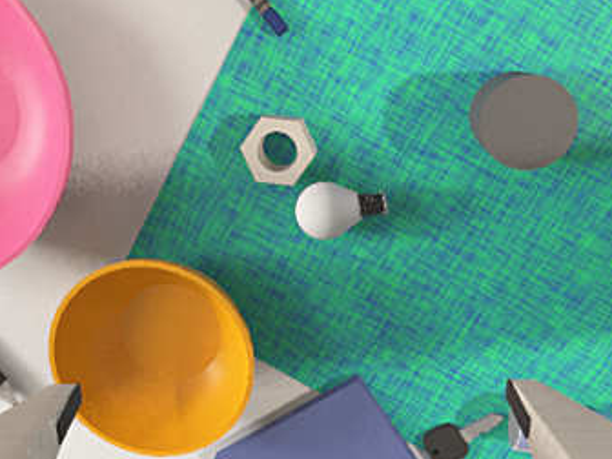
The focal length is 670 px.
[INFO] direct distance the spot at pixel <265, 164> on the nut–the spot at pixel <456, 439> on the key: 18.4 cm
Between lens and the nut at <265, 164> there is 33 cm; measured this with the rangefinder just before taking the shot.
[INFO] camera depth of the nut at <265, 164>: 33 cm
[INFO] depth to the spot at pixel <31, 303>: 38.1 cm
